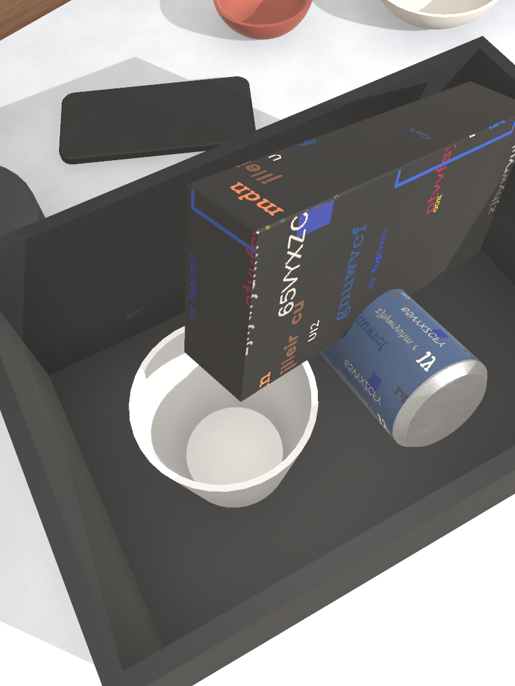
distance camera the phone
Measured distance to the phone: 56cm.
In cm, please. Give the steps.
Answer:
Depth = 56.0 cm (given)
So the depth is 56.0 cm.
